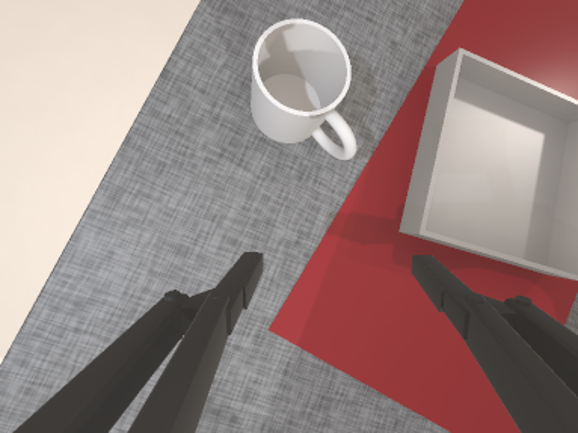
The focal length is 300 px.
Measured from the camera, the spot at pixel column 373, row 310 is 28 cm away.
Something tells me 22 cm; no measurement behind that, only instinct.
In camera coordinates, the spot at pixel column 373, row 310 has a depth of 28 cm.
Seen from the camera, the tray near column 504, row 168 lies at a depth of 29.4 cm.
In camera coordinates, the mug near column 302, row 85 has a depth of 26.4 cm.
